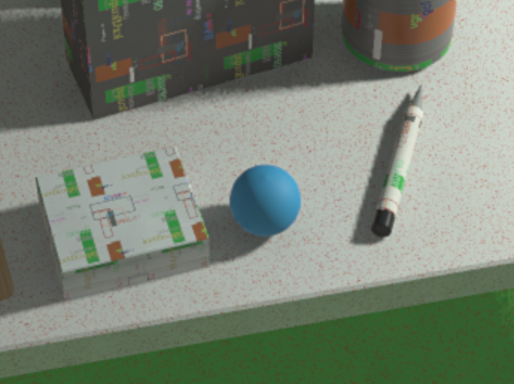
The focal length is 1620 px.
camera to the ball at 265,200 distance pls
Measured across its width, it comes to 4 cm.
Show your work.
Physical size ≈ 4.0 cm (from the question)
Endpoints: (240, 175), (289, 224)
Size in pixels = √((289 − 240)² + (224 − 175)²) = 69 px
Distance = focal length × physical size / size in pixels = 1620 × 4.0 / 69 = 93.9 cm
